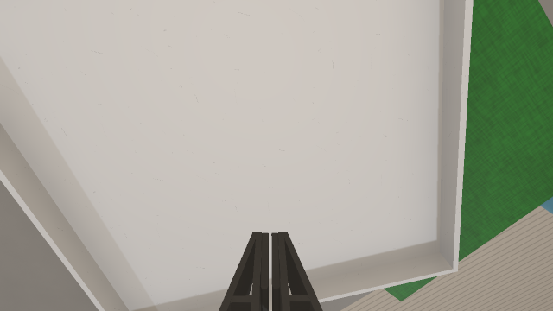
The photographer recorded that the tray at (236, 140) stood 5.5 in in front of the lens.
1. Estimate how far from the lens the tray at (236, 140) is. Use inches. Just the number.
5.5
